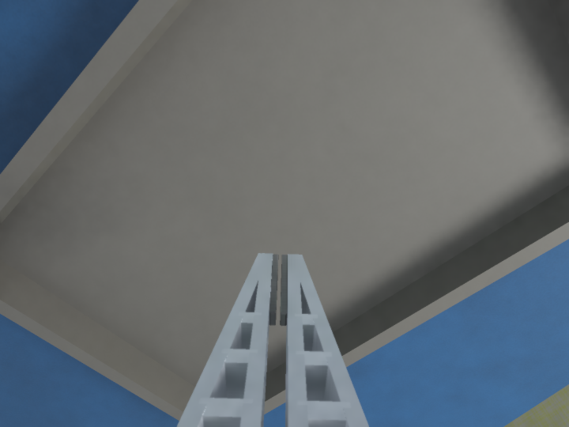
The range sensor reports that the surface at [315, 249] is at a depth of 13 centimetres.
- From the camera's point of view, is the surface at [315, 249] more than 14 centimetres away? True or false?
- false
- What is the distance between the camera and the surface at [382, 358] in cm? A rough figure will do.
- approx. 16 centimetres
